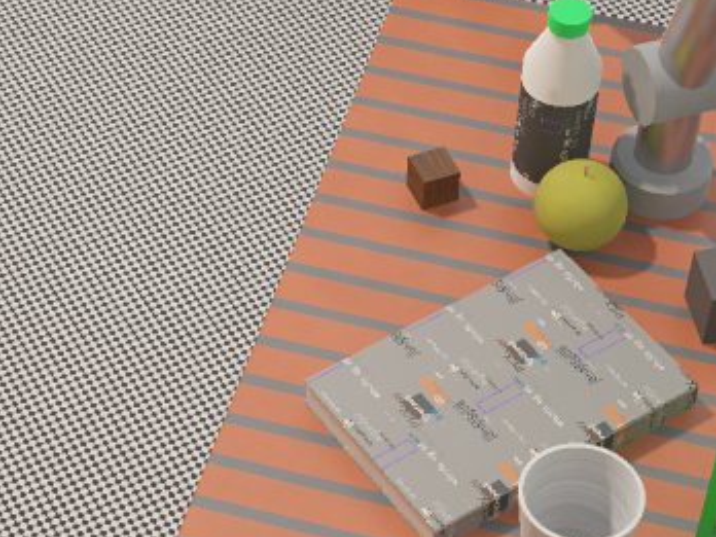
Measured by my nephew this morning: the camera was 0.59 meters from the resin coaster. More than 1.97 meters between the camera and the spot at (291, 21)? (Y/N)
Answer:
Y
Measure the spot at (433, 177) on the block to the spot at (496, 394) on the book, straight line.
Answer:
Going straight from the spot at (433, 177) on the block to the spot at (496, 394) on the book covers 0.2 meters.
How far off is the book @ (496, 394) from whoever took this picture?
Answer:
The camera sees the book @ (496, 394) at a depth of 1.47 meters.
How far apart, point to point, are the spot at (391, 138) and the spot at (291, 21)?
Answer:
From the spot at (391, 138) to the spot at (291, 21) it is 1.44 meters.
